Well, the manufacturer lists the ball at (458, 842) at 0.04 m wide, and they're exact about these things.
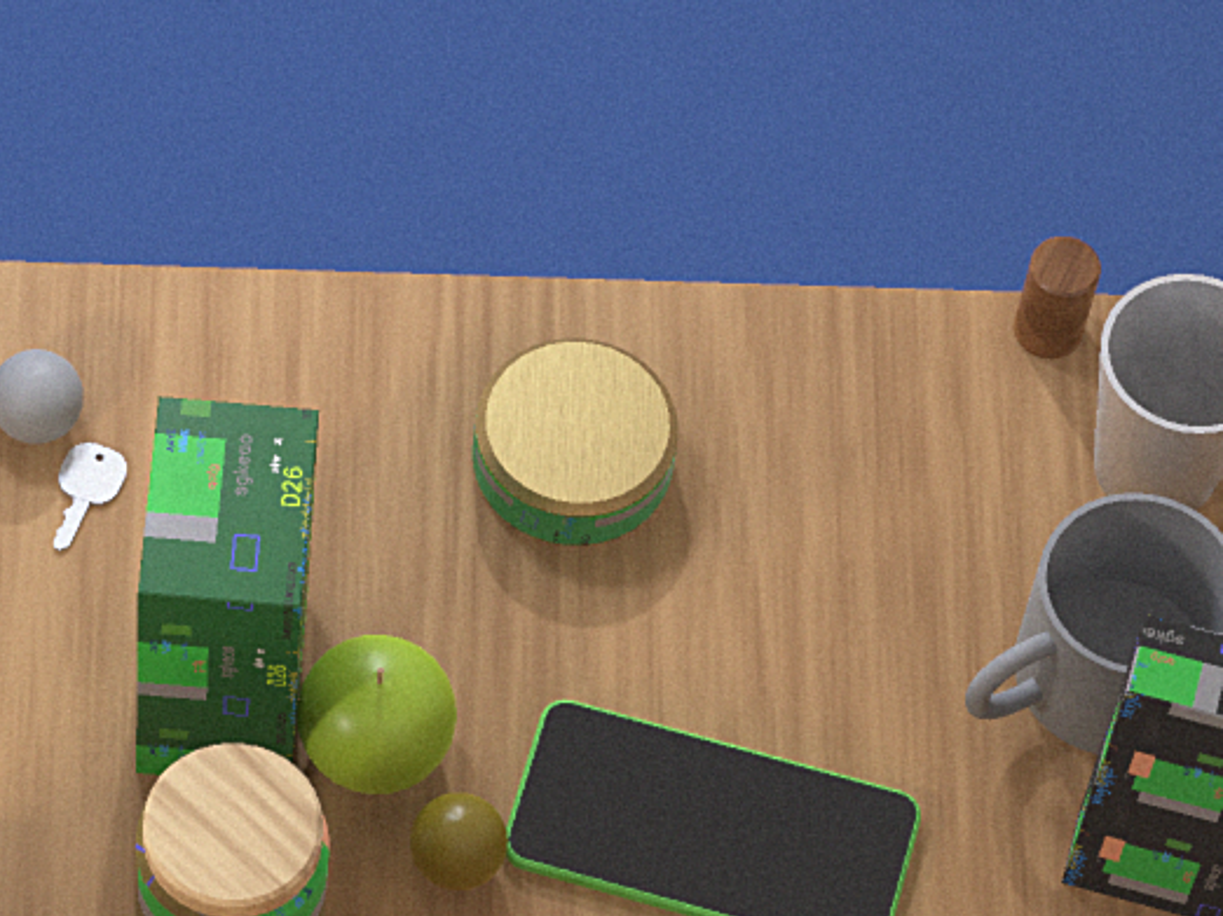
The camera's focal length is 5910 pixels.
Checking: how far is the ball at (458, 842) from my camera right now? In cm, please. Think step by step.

Actual span ≈ 4.0 cm (as stated)
Edges: (411, 841), (507, 841)
Apparent span = 507 - 411 = 96 px
Distance = focal length · actual span / apparent span = 5910 · 4.0 / 96 = 246.2 cm
